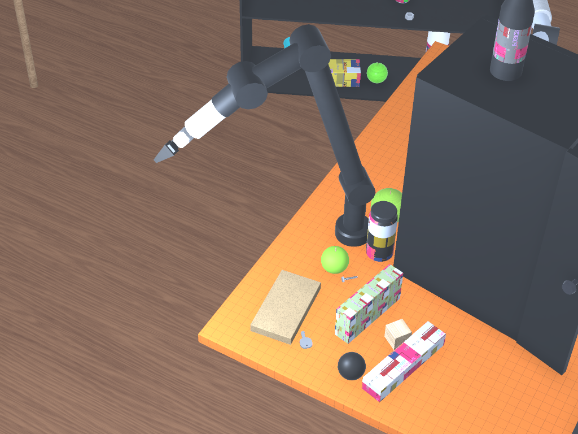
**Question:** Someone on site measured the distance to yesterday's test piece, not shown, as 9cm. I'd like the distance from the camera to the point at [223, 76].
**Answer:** It's 402cm away.

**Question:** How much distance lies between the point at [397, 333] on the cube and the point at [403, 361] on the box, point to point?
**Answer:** They're about 7cm apart.

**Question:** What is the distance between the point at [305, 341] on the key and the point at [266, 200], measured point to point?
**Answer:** 132cm or so.

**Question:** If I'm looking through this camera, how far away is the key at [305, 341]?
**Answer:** Estimated at 230cm.

